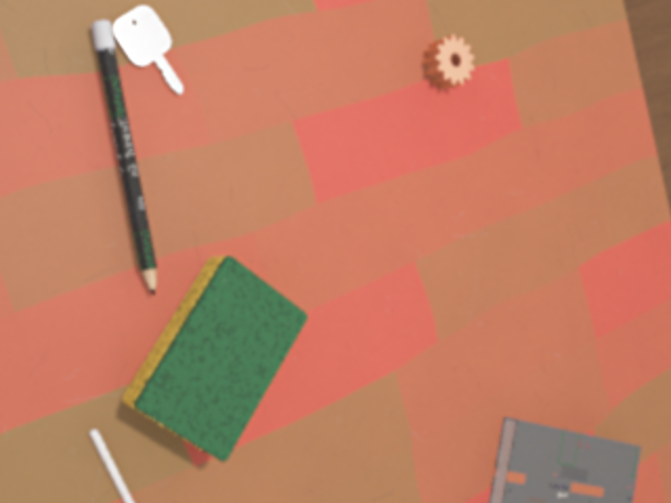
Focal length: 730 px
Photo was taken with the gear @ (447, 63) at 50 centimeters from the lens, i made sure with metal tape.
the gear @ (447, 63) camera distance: 50 centimeters
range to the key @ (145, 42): 40 centimeters
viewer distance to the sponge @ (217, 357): 39 centimeters
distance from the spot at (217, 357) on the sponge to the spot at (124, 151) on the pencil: 12 centimeters
